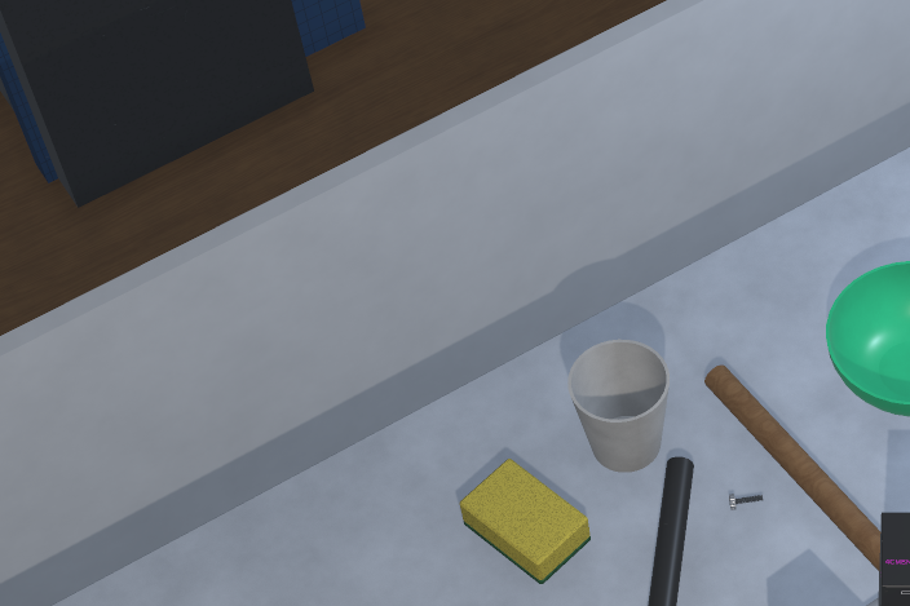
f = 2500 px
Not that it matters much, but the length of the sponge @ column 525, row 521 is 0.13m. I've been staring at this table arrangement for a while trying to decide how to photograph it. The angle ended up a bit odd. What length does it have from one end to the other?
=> 0.13m
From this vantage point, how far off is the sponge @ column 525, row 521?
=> 2.73m
